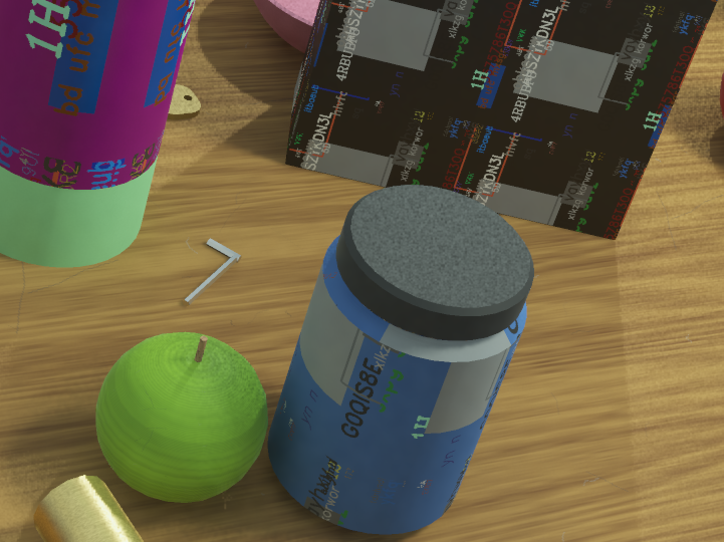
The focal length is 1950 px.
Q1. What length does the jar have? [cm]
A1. About 12.5 centimetres.

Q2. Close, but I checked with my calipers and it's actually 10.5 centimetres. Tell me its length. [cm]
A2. 10.5 centimetres.

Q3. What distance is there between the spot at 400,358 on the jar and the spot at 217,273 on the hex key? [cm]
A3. About 13.6 centimetres.

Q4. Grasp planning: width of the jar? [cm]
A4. About 6 centimetres.

